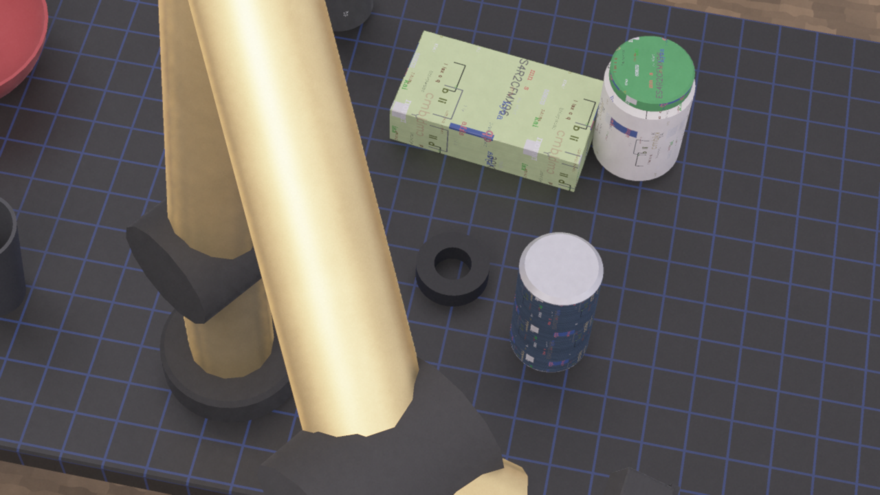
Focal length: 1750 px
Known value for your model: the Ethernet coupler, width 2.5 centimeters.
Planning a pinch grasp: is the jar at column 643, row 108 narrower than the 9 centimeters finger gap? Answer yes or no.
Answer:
Yes.
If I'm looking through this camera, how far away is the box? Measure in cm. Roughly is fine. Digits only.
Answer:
154
